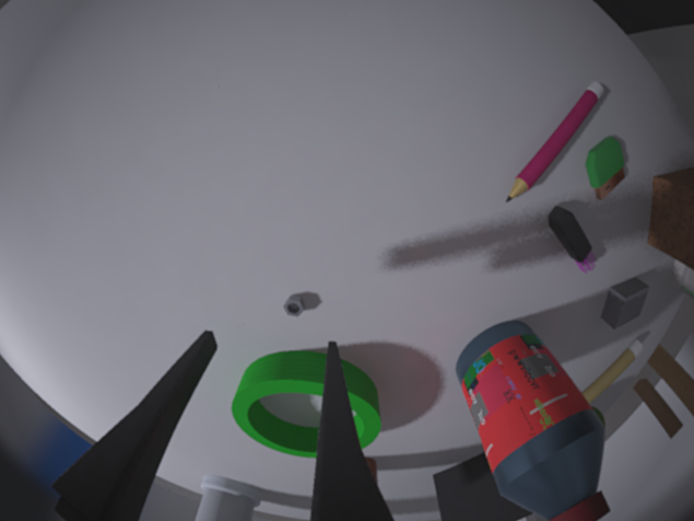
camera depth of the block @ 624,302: 12.1 centimeters
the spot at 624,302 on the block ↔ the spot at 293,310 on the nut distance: 23.3 centimeters
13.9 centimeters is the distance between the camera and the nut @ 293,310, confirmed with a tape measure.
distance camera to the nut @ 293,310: 13.9 centimeters
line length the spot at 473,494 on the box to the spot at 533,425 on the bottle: 20.5 centimeters
